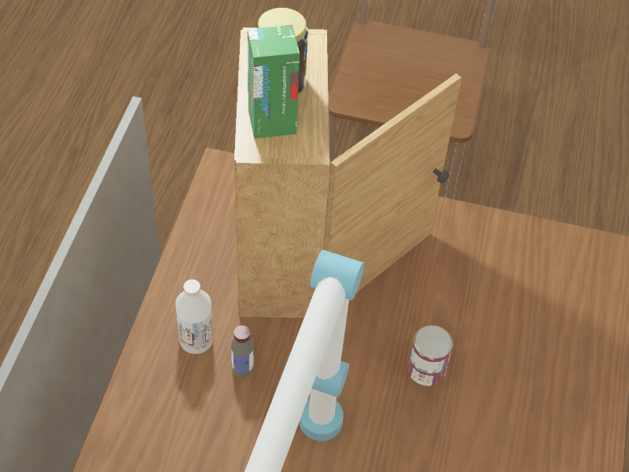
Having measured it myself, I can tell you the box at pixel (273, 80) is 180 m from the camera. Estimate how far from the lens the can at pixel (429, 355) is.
Approx. 202 cm.

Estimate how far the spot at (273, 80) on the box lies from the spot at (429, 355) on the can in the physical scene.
Approx. 61 cm.

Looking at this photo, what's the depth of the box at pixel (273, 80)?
Roughly 175 cm. The 180 m figure must have the wrong number or unit.

